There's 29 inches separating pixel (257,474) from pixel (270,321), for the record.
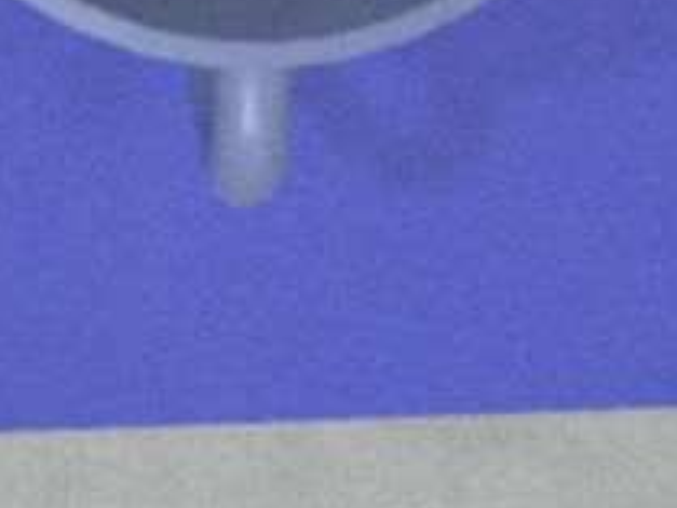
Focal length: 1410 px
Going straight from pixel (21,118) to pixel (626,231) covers 6.7 inches.
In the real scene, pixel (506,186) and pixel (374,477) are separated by 30.1 inches, point to point.
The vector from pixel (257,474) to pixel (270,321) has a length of 29 inches.
